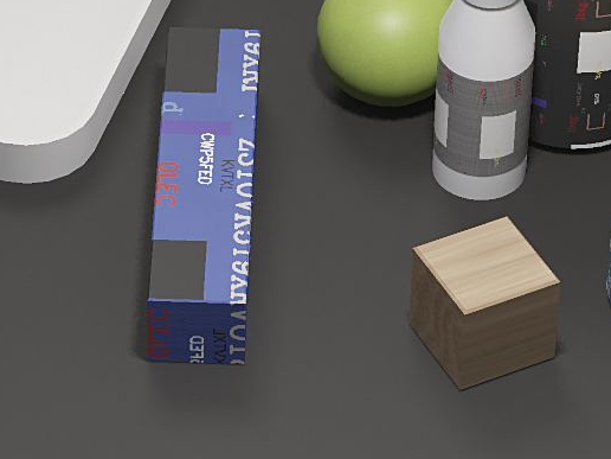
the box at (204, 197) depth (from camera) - 2.13 m.
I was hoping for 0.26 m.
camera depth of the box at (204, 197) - 2.13 m.
